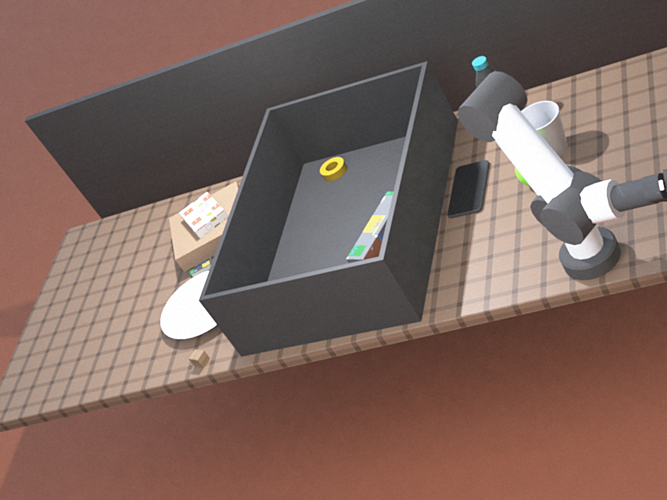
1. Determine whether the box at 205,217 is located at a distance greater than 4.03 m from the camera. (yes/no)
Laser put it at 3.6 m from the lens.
No.
